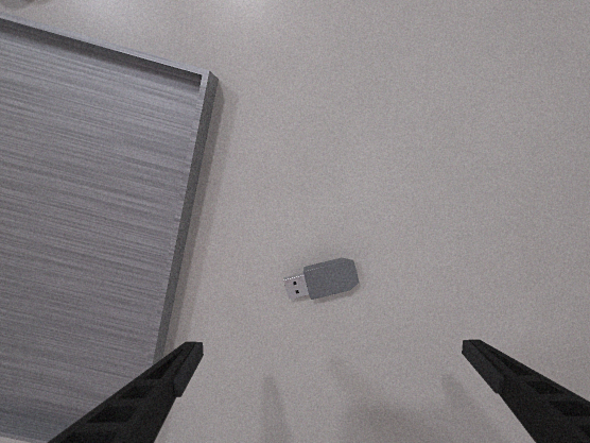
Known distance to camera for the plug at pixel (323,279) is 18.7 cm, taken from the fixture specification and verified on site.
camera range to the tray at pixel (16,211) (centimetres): 19.4
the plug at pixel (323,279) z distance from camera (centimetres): 18.7
